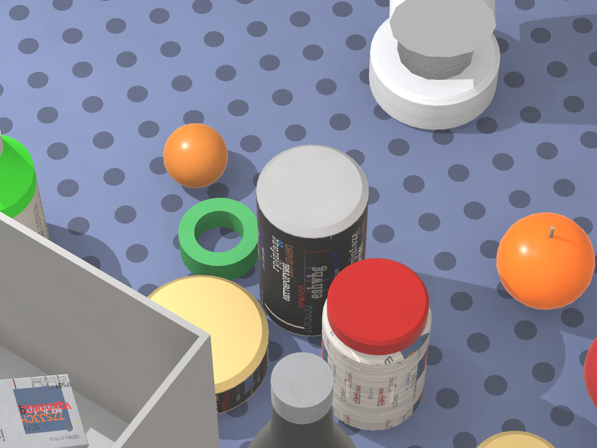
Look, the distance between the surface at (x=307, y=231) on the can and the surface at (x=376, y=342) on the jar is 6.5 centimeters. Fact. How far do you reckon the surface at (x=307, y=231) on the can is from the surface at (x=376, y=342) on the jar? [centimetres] 6.5 centimeters
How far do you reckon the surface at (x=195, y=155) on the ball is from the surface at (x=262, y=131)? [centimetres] 6.3 centimeters
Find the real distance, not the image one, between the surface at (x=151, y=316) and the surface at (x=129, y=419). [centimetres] 12.9 centimeters
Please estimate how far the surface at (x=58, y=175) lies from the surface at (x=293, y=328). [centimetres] 16.9 centimeters
